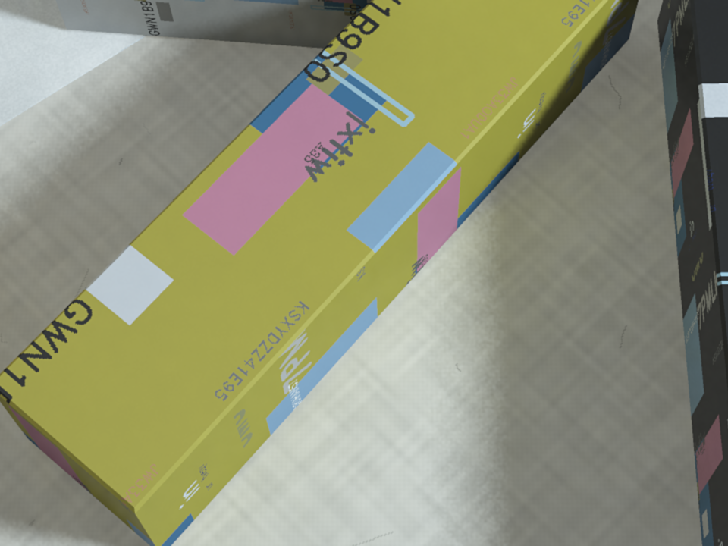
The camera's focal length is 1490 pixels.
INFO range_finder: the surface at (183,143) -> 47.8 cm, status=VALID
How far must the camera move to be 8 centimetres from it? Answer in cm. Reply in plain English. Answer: Going by the figure you gave, it's 39.8 centimetres.
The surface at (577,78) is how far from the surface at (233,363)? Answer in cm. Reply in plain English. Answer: I get 15.1 centimetres.
